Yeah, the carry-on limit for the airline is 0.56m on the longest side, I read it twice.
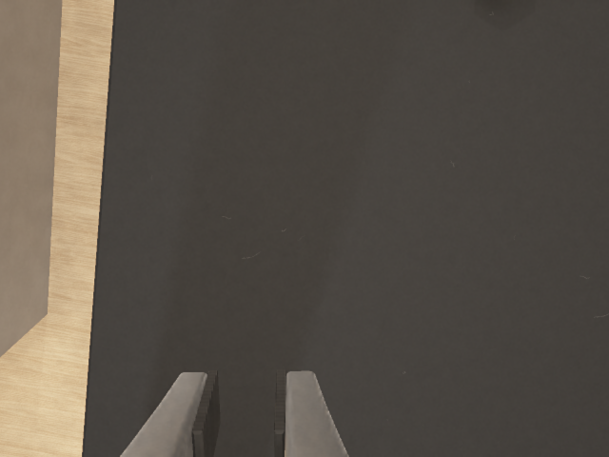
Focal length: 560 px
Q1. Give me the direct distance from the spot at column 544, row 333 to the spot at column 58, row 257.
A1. 0.977m

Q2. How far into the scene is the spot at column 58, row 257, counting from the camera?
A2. 1.063m

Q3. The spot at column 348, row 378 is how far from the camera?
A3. 0.295m

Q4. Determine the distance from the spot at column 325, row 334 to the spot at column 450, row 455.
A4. 0.098m

